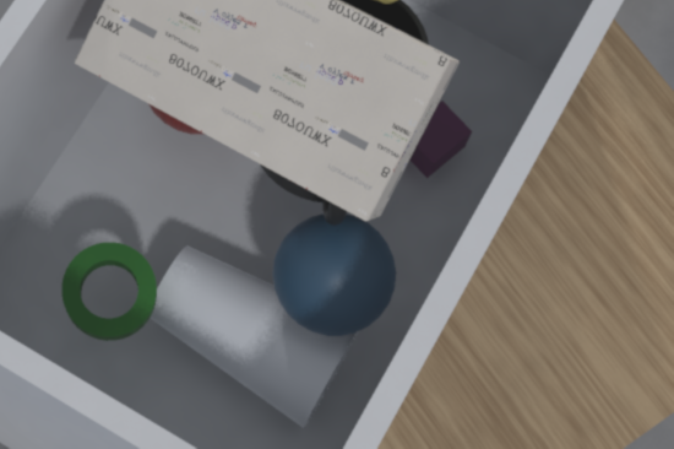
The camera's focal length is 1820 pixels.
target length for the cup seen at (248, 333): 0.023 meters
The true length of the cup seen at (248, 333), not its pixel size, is 0.109 meters.
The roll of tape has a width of 0.052 meters.
